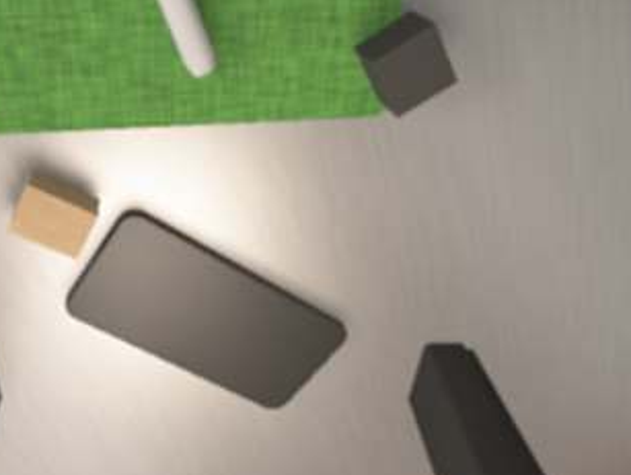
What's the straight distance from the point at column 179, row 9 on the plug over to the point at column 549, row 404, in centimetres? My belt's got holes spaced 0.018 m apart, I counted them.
36.5
